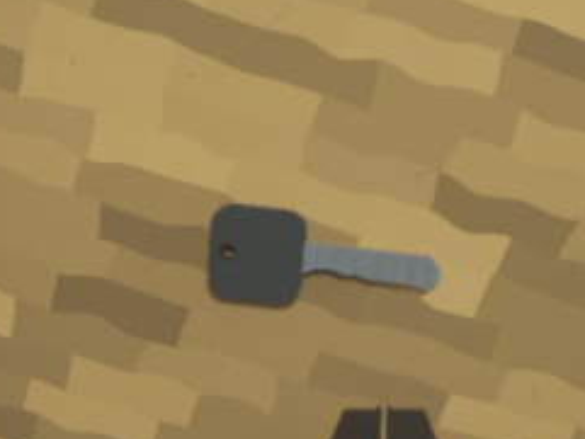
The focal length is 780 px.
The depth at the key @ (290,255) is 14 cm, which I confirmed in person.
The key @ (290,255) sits 14 cm from the camera.
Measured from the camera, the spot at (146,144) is 14.2 cm away.
